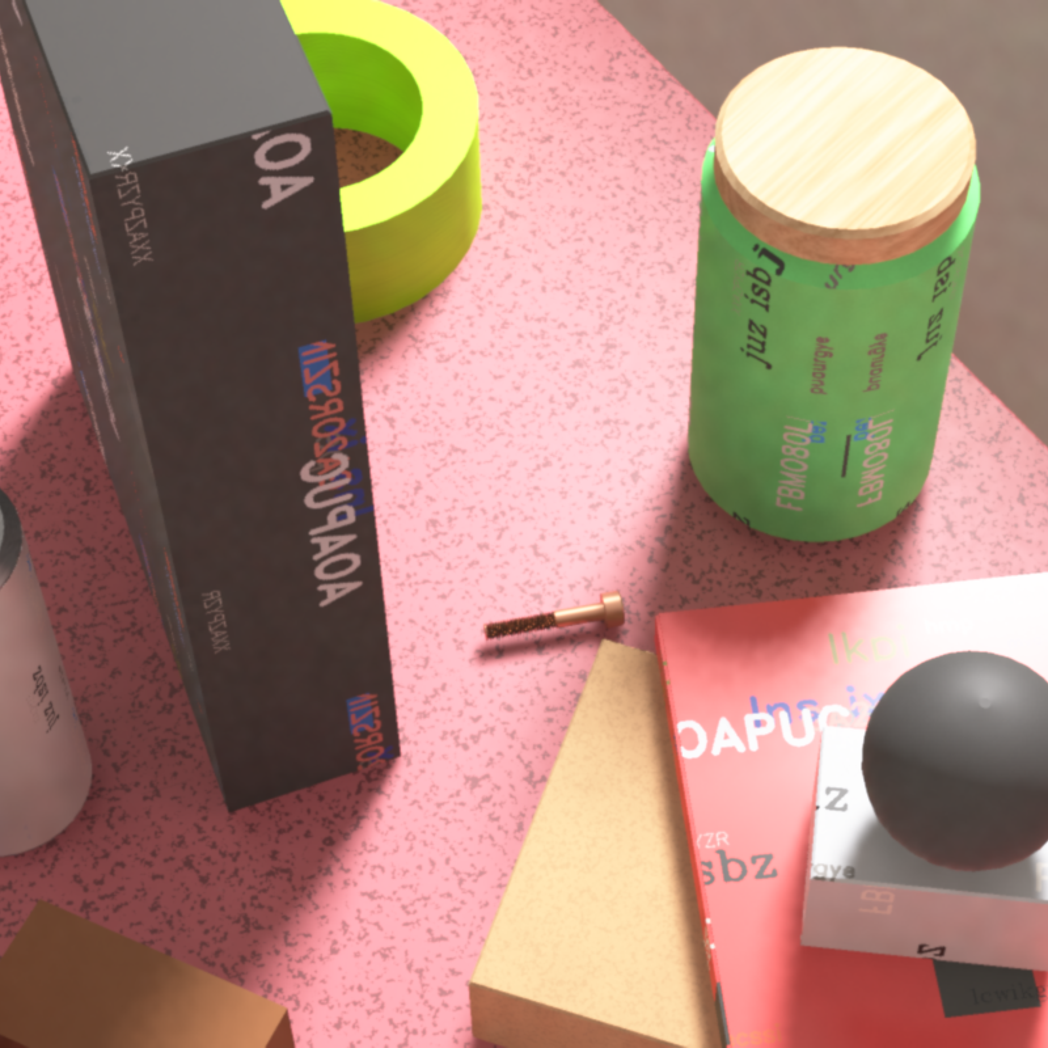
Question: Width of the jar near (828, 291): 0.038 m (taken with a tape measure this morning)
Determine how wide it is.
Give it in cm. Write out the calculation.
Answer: Actual size ≈ 3.8 cm (from the question)
No estimate is needed, so the answer is 3.8 cm.
